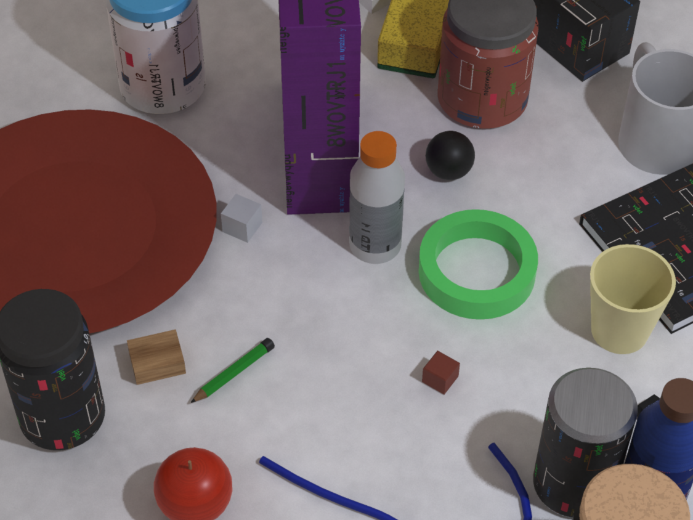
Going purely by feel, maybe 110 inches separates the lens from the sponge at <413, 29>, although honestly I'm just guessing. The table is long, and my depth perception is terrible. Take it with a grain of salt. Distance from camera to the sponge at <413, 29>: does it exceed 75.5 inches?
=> no
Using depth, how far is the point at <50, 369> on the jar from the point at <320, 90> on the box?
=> 12.6 inches
